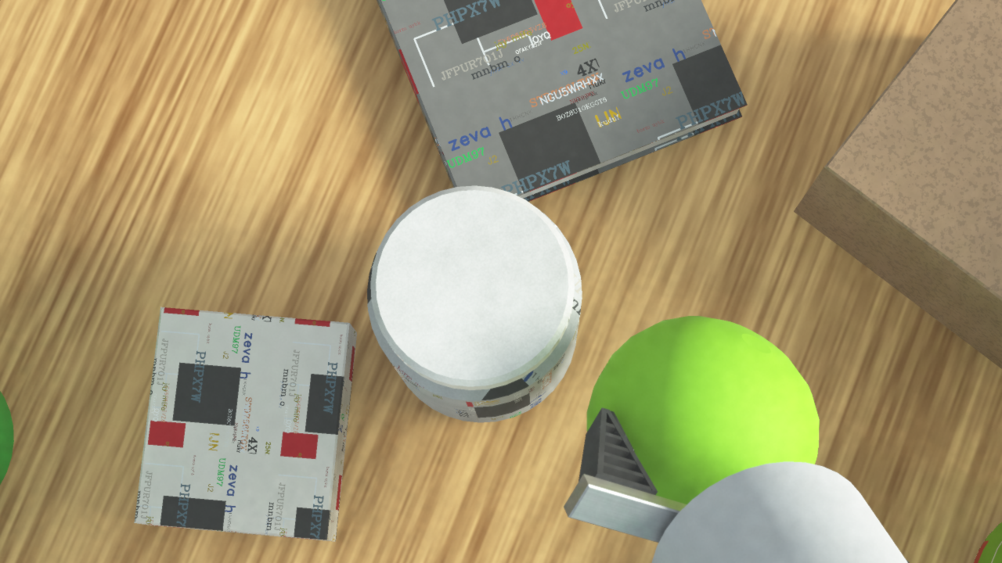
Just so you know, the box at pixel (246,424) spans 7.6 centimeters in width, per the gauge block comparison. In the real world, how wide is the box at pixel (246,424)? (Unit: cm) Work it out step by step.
Actual span = 7.6 cm, as given
So the width is 7.6 cm.
